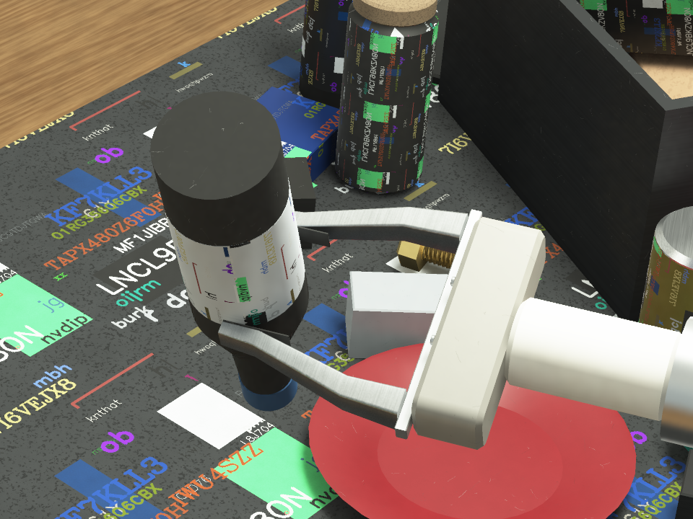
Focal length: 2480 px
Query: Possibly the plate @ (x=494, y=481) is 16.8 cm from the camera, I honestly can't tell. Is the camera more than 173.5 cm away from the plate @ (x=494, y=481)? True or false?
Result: False
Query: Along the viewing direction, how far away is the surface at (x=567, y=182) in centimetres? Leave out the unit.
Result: 169.5
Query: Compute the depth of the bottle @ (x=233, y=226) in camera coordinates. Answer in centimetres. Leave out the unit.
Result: 113.9
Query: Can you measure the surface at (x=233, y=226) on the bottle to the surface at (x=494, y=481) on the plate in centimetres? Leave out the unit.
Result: 41.9
